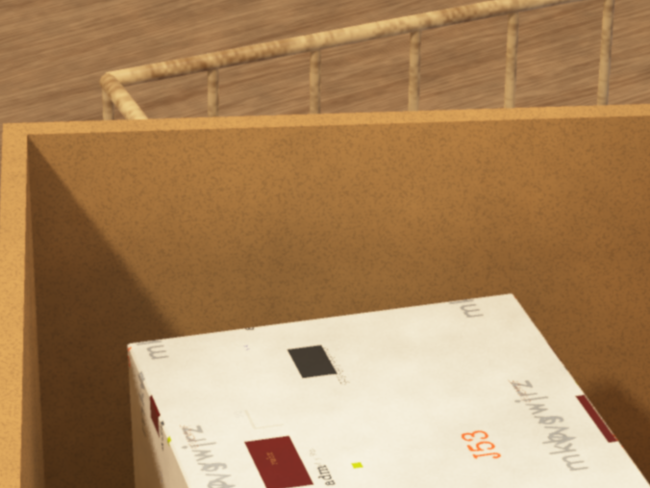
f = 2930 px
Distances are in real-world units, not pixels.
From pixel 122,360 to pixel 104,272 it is 4 cm.
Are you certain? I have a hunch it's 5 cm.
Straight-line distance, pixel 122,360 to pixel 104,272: 4 cm.
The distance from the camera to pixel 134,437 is 101 cm.
